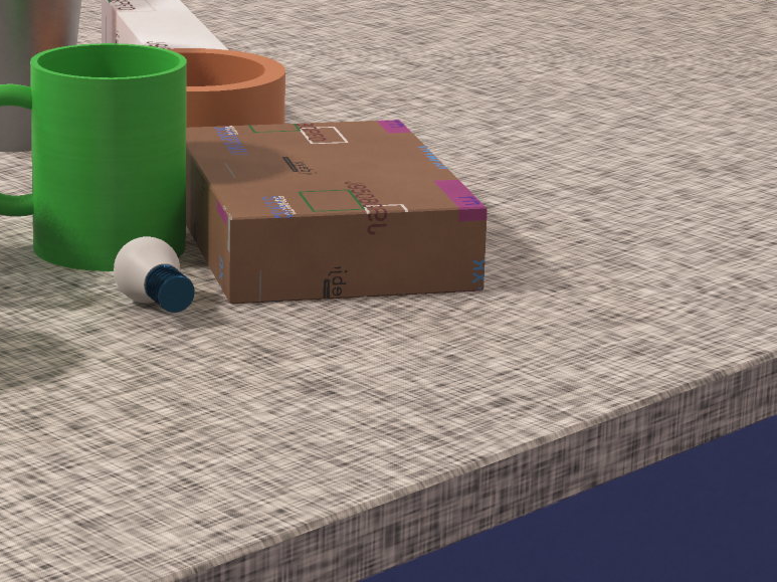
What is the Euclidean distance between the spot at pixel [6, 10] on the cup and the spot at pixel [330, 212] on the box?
Approximately 11 inches

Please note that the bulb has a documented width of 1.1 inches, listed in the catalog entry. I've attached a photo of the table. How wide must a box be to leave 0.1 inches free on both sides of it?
1.3 inches

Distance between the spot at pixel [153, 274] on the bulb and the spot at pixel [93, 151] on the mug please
Approximately 3.1 inches

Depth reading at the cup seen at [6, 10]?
Approximately 48.8 inches

